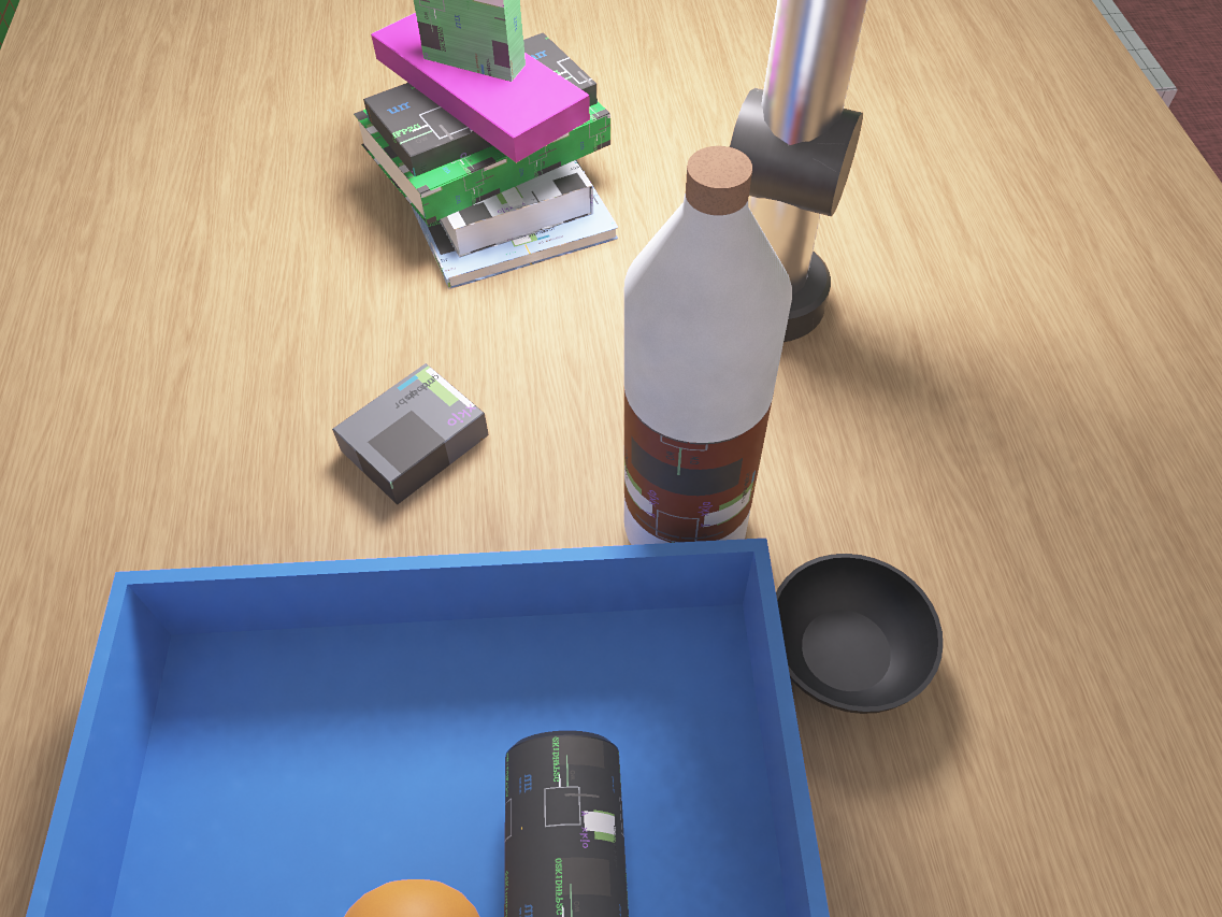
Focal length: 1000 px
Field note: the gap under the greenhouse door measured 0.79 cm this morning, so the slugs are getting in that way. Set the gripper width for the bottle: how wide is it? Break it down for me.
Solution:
Depth ≈ 52.4 cm
Edges: (625, 345), (782, 346)
Span in the image = √((782 − 625)² + (346 − 345)²) = 157 px
Real span = depth × span in the image ÷ focal length = 52.4 × 157 ÷ 1000 = 8.2 cm
